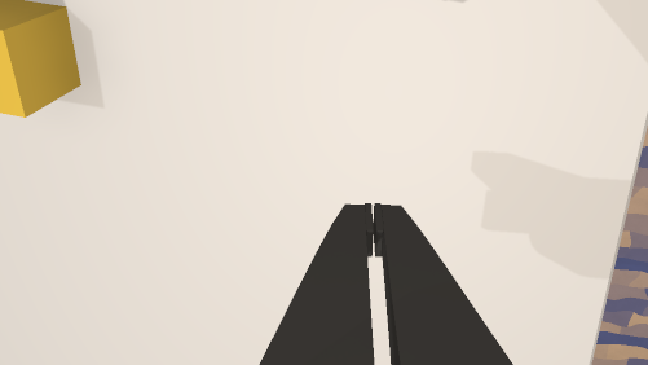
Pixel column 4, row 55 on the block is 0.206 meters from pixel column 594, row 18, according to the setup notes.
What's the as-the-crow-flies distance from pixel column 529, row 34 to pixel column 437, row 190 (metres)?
0.072
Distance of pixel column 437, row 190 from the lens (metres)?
0.221
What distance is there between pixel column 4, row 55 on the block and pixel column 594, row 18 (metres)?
0.206
